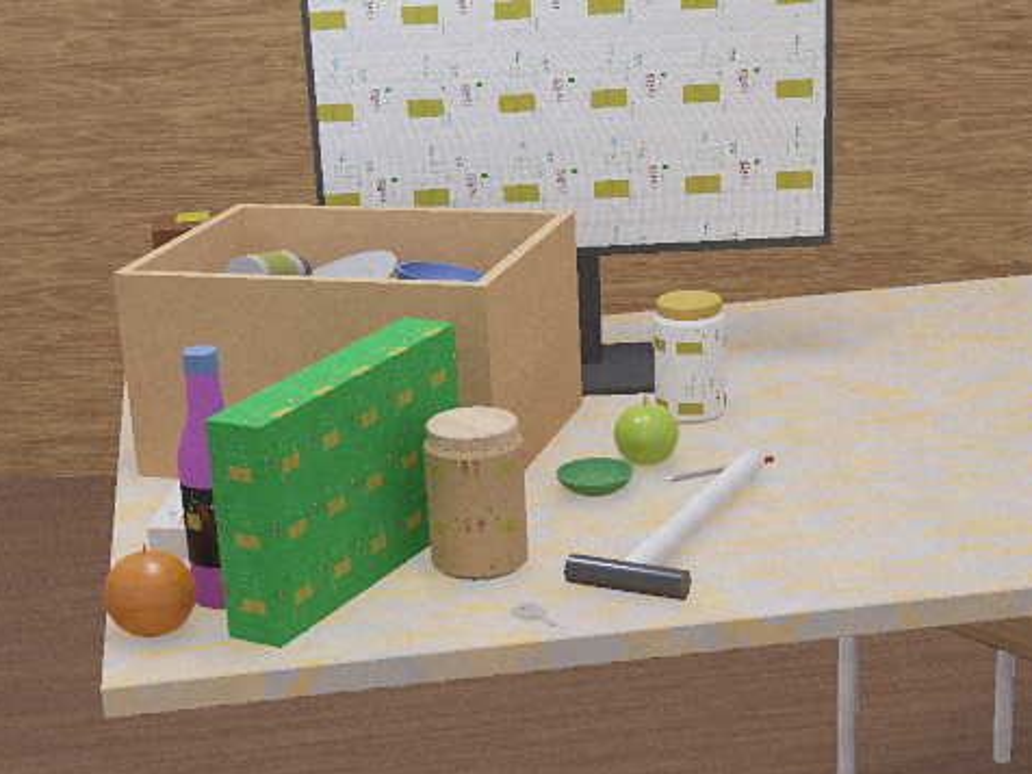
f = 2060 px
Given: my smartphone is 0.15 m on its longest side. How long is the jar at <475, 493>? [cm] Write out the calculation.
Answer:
Distance ≈ 184.6 cm
Opposite edges: (470, 407), (482, 580)
Size in the image = sqrt((482 - 470)^2 + (580 - 407)^2) = 173 px
True size = distance * size in the image / focal length = 184.6 * 173 / 2060 = 15.5 cm
